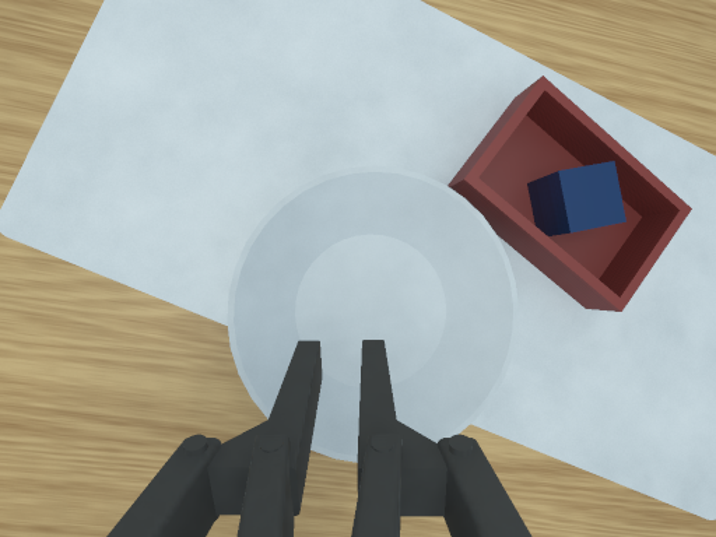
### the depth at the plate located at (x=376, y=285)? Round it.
26 centimeters

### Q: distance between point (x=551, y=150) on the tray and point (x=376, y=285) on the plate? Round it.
13 centimeters

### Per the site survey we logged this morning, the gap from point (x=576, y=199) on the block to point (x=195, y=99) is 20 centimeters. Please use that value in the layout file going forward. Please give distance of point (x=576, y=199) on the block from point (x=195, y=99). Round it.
20 centimeters

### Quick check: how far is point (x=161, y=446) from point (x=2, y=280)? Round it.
11 centimeters

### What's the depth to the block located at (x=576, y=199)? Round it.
25 centimeters

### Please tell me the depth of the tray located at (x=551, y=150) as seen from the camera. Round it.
28 centimeters

